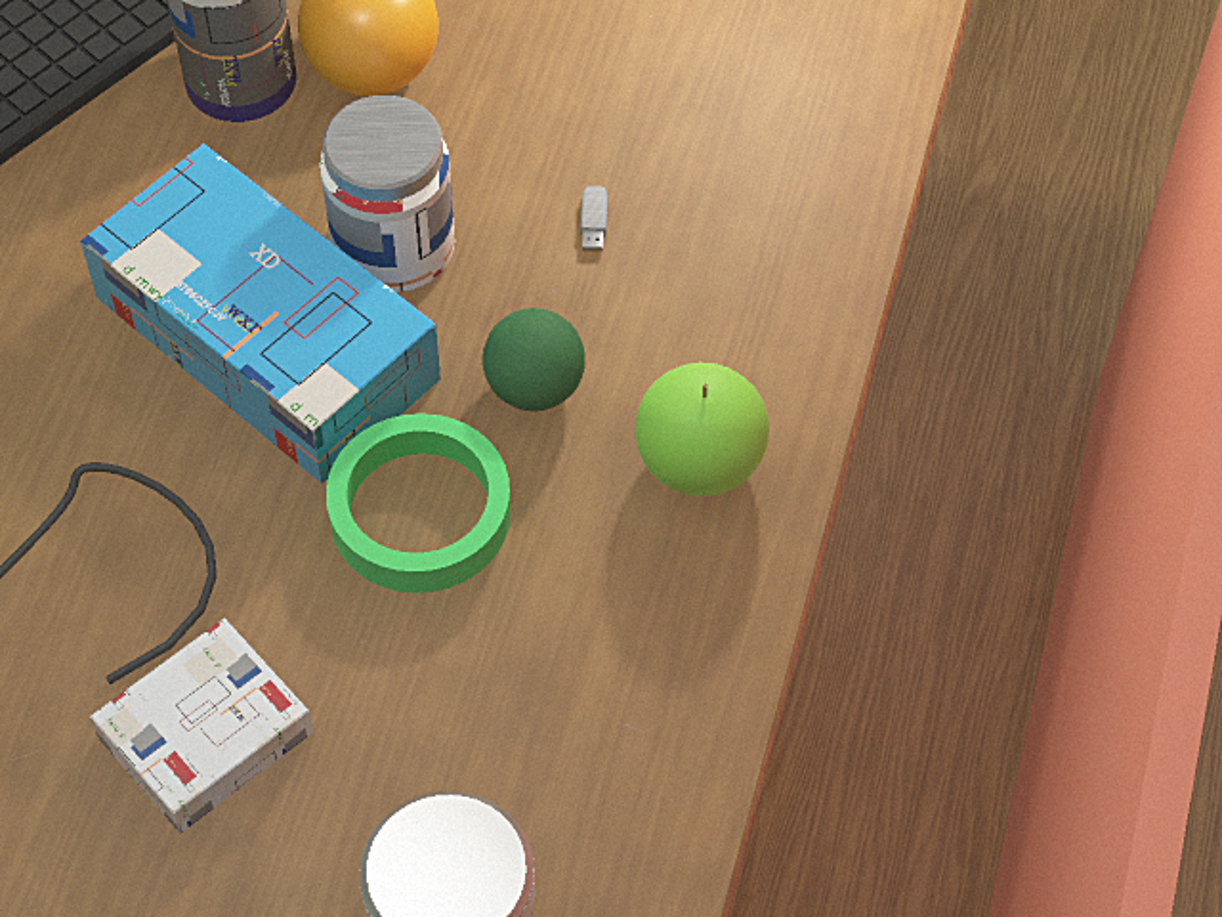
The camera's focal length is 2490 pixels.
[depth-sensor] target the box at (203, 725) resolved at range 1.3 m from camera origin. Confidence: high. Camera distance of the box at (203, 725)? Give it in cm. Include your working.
Distance from the camera ≈ 130.0 cm (as stated)
So the depth is 130.0 cm.
